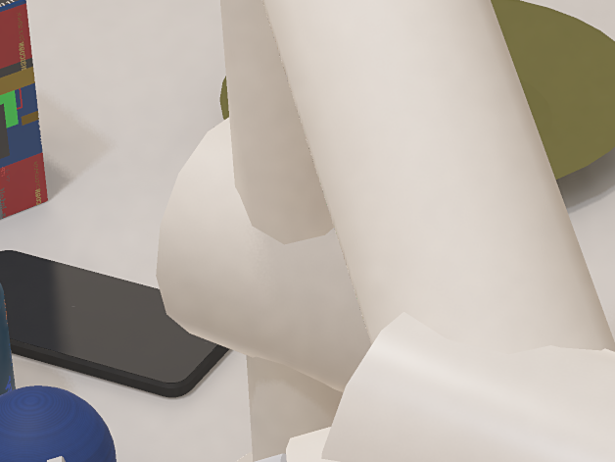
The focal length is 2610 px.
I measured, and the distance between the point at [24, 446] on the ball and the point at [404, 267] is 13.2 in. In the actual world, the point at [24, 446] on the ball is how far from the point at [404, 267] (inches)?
You said it's 13.2 in.
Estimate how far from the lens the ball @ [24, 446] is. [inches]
It's 42.9 in away.
